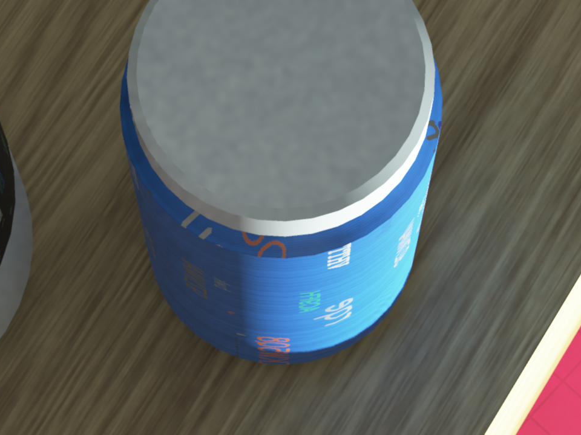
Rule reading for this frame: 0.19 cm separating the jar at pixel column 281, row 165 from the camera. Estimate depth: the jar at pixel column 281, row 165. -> I think there's been a mix-up: it looks like 45.1 cm, not 0.19 cm.
